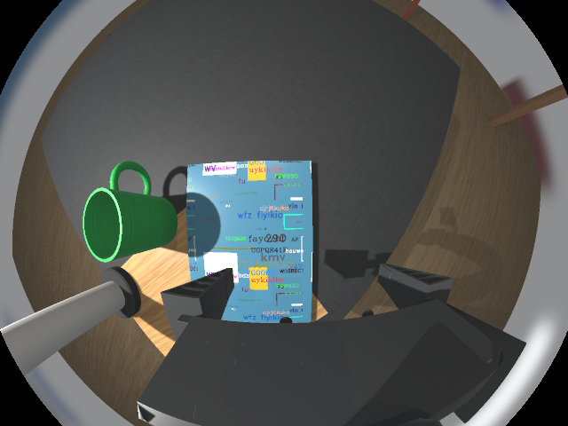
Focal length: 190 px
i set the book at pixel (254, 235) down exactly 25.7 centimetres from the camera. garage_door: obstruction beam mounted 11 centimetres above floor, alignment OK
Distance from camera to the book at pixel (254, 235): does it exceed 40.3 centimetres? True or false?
false
